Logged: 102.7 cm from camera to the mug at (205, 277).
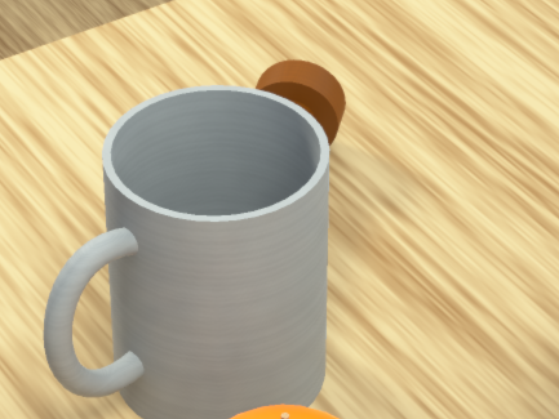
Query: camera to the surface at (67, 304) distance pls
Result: About 102 cm.
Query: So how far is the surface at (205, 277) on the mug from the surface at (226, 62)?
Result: About 32.6 cm.
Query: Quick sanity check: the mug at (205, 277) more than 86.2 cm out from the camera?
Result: Yes.
